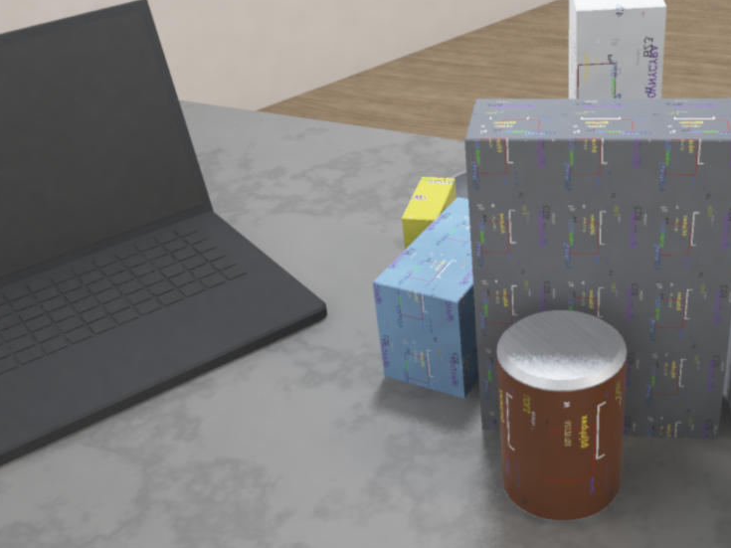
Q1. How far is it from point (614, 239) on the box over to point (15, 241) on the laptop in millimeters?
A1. 531 mm.

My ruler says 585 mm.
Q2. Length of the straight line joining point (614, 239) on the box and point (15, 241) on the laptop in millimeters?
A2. 585 mm.

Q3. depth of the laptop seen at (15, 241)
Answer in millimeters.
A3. 956 mm.

